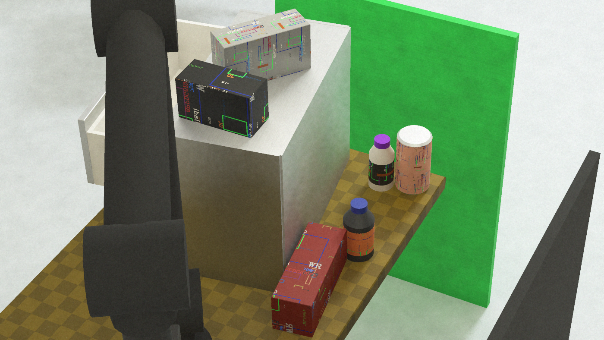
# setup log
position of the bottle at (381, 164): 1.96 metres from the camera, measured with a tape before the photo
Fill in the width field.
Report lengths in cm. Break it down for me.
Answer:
Distance from the camera = 196.0 cm (from the question)
Edges: (369, 162), (394, 163)
Span in pixels = √((394 − 369)² + (163 − 162)²) = 25 px
Focal length ≈ 1240 px
Physical span = distance from the camera × span in pixels / focal length = 196.0 × 25 / 1240 = 4.0 cm
